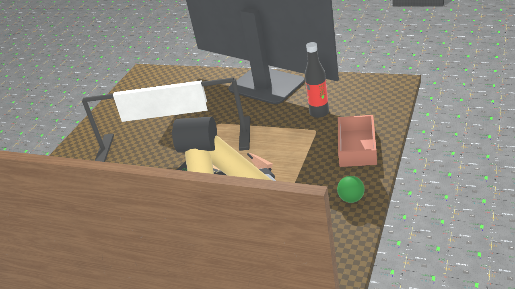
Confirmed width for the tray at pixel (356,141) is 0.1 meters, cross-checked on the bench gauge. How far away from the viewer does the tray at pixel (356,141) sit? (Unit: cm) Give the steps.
Physical span = 10.0 cm (from the question)
Endpoints: (338, 142), (375, 139)
Span in pixels = sqrt((375 - 338)**2 + (142 - 139)**2) = 37 px
Focal length ~ 600 px
Depth = focal length * physical span / span in pixels = 600 * 10.0 / 37 = 162.2 cm
